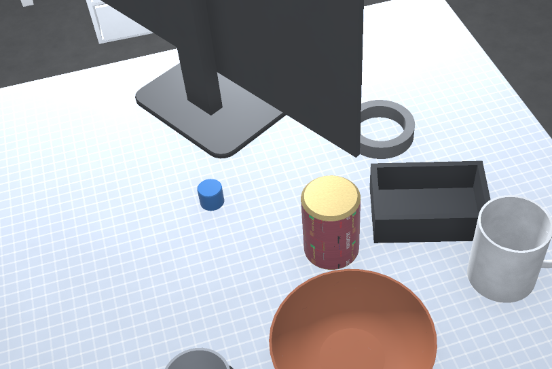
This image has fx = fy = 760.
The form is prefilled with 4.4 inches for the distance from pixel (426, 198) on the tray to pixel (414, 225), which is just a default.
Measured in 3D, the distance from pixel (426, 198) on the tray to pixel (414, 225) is 3.4 inches.
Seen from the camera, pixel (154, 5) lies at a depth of 45.9 inches.
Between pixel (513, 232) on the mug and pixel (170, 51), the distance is 26.3 inches.
